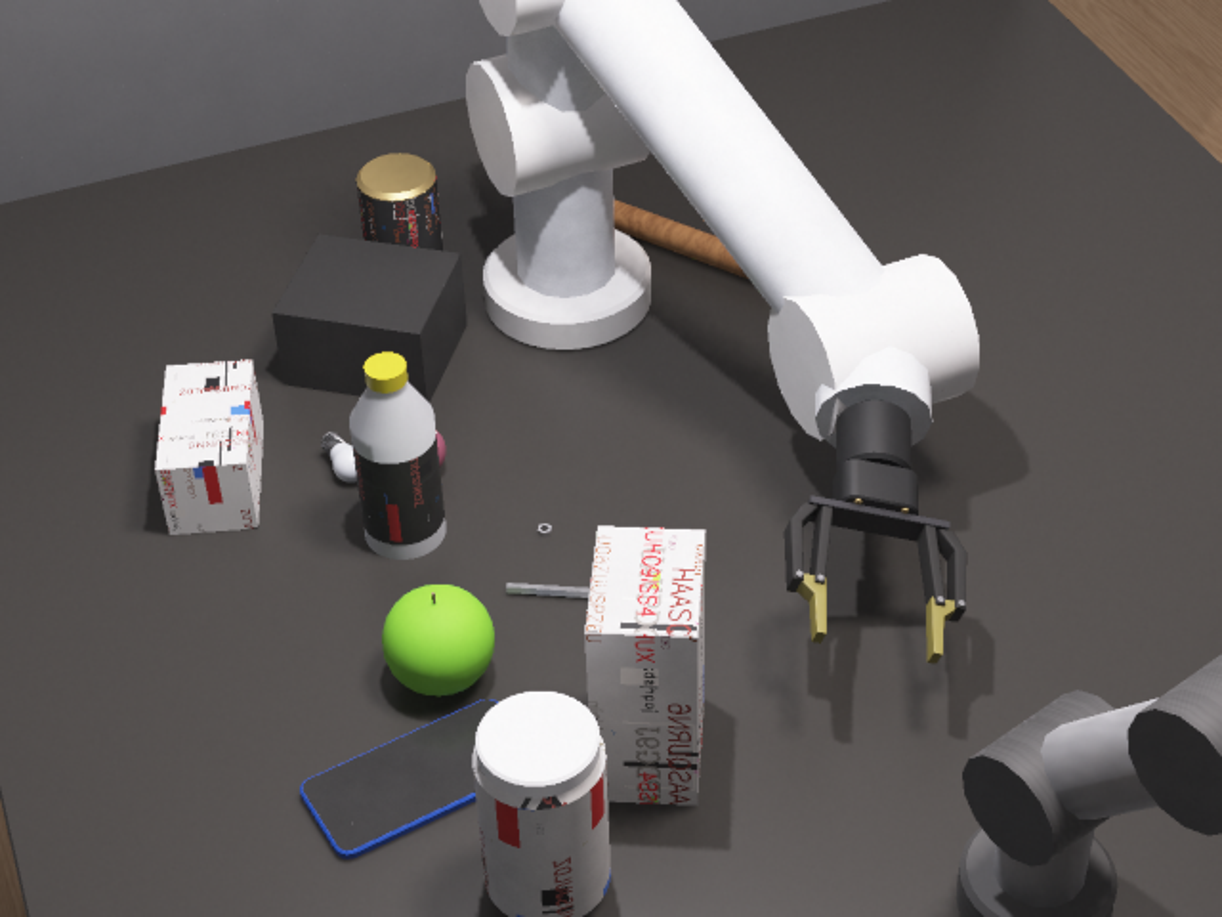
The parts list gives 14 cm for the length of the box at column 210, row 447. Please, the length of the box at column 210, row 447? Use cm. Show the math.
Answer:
Physical size ≈ 14.0 cm (given)
There's nothing to calculate: the length is 14.0 cm.
